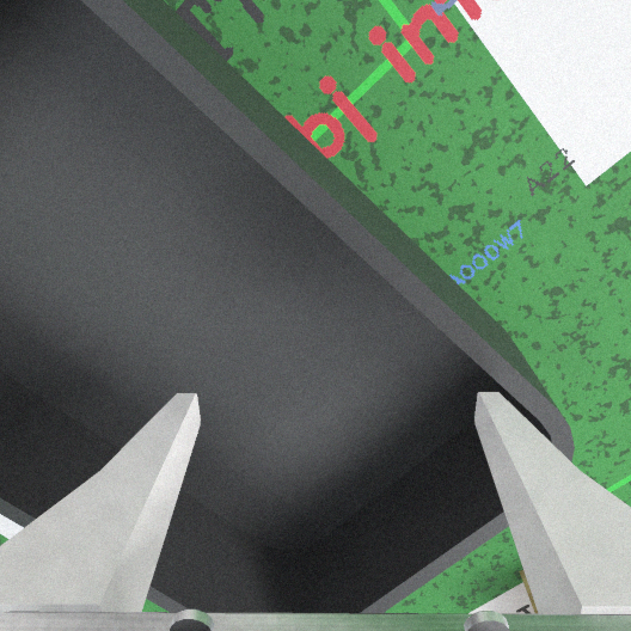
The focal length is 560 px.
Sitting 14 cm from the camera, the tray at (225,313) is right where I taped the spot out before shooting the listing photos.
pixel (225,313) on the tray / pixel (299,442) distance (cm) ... 4
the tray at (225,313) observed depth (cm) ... 14
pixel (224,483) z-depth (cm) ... 16
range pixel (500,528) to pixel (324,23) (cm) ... 12
